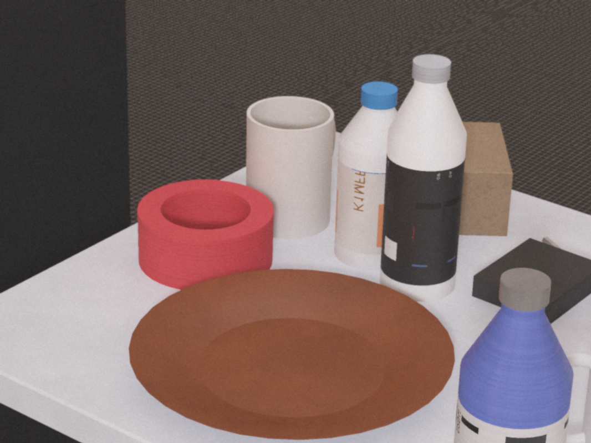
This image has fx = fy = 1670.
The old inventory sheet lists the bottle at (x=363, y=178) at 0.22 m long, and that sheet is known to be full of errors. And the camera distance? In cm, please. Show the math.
Physical size: about 16.0 cm
Edge pixels: (352, 266), (372, 82)
Size in the image = sqrt((372 - 352)^2 + (266 - 82)^2) = 185 px
Depth = focal length * physical size / size in the image = 1670 * 16.0 / 185 = 144.4 cm
